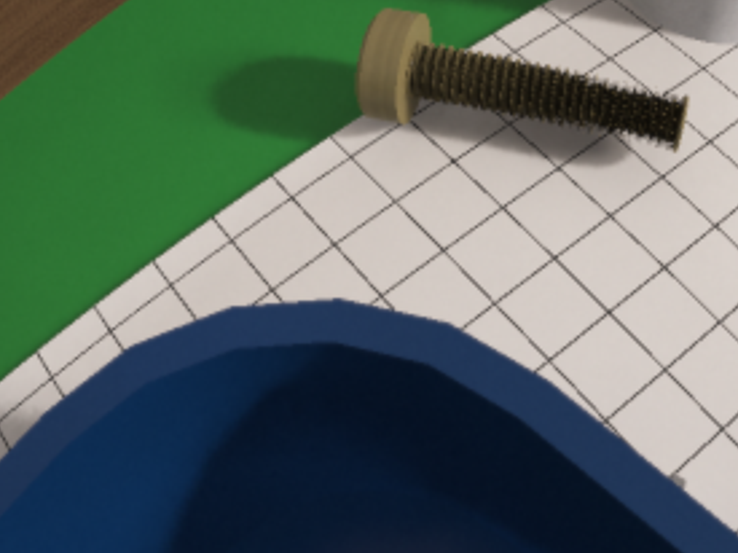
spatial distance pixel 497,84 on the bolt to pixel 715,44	5.8 centimetres.
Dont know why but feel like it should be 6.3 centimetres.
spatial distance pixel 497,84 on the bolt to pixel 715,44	5.8 centimetres.
